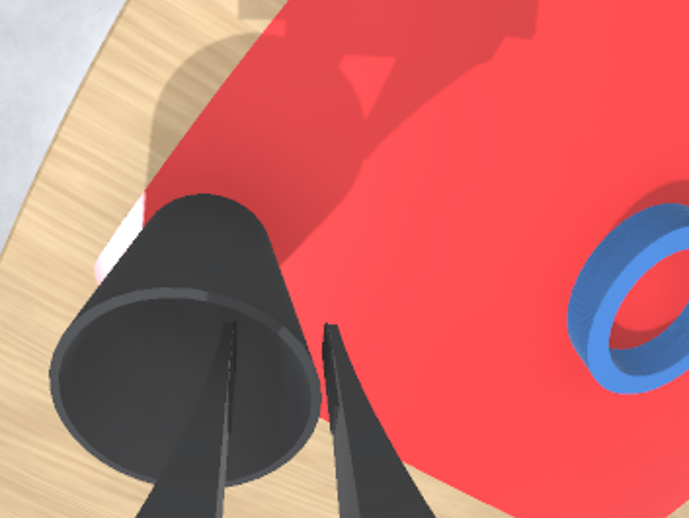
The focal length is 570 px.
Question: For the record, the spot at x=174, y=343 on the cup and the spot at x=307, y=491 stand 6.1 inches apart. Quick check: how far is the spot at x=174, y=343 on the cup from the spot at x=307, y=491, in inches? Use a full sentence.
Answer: The vector from the spot at x=174, y=343 on the cup to the spot at x=307, y=491 has a length of 6.1 inches.

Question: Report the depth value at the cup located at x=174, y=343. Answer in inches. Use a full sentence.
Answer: The z-distance from the camera to the cup located at x=174, y=343 is 8.9 inches.

